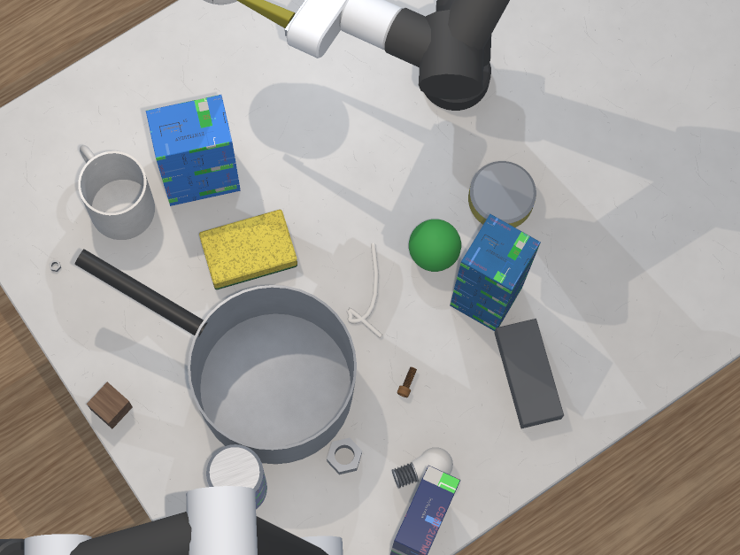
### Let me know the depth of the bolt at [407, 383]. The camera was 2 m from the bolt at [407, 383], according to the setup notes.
2 m.

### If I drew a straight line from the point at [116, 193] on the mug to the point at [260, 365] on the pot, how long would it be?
0.3 m.

